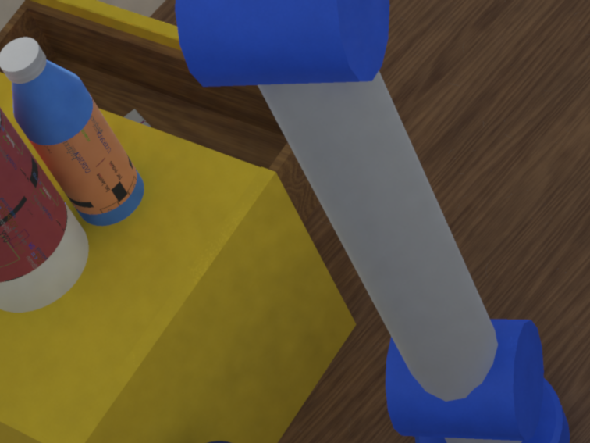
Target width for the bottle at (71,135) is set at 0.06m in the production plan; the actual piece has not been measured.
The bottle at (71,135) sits 1.34m from the camera.
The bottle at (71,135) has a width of 0.05m.
